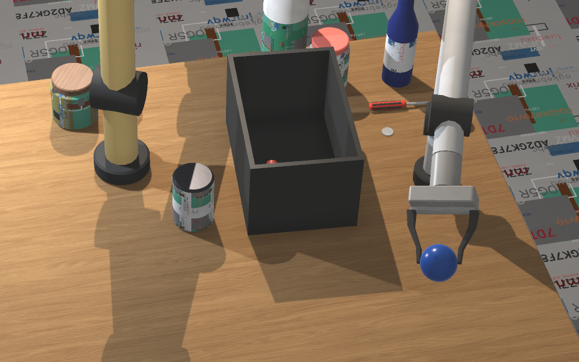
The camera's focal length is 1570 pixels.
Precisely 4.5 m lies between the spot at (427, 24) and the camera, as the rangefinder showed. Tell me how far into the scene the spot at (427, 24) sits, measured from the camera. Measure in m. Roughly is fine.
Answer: 4.5
